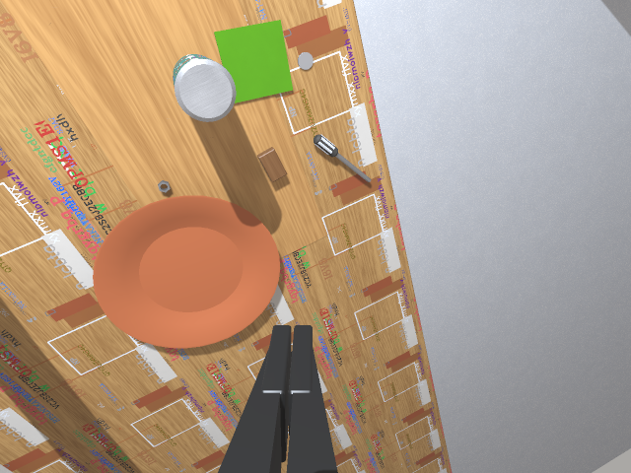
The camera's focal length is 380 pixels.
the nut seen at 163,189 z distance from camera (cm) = 48.7
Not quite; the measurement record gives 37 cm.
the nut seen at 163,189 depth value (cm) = 37
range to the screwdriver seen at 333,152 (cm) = 40.4
